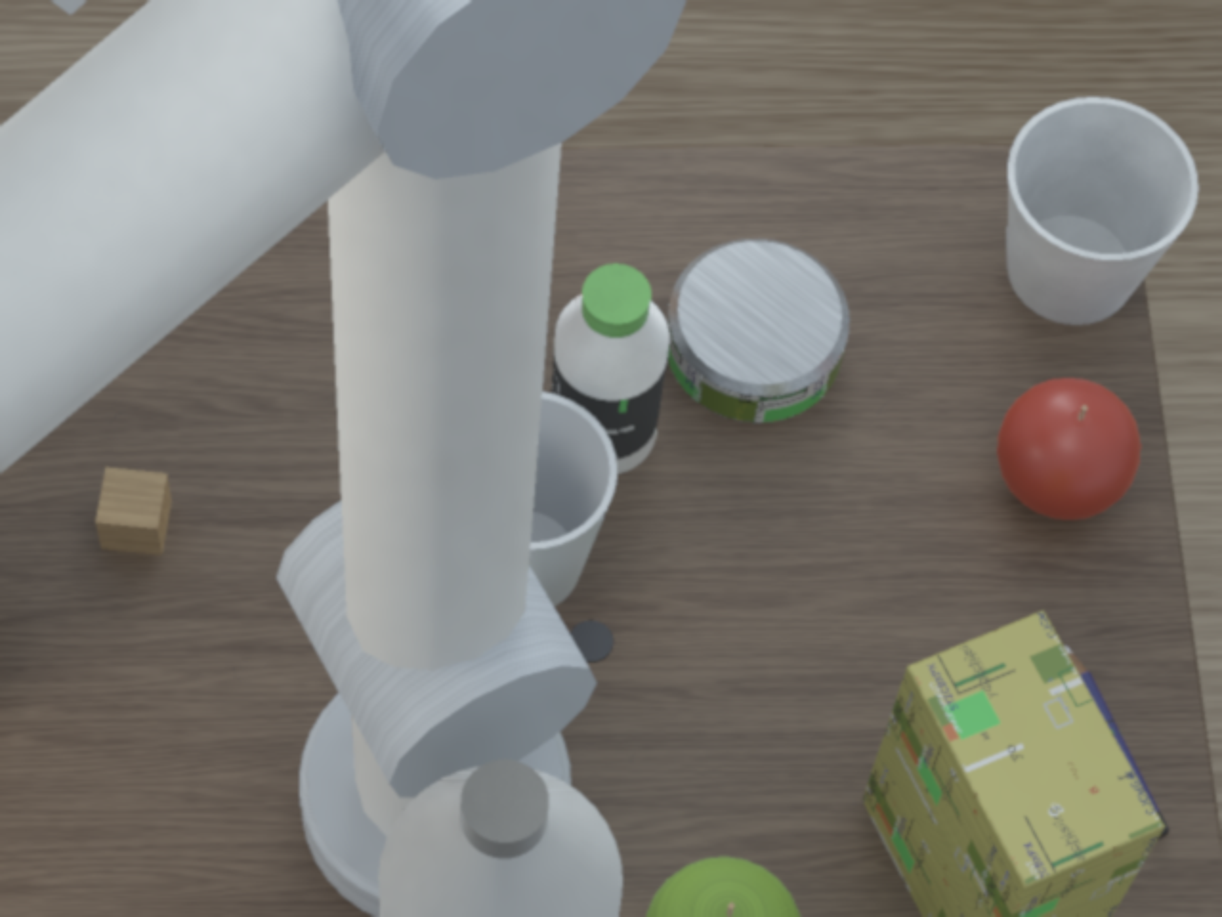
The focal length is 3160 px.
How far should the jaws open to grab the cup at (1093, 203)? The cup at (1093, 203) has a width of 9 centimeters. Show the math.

Actual size: about 9.0 cm, as given
So the width is 9.0 cm.
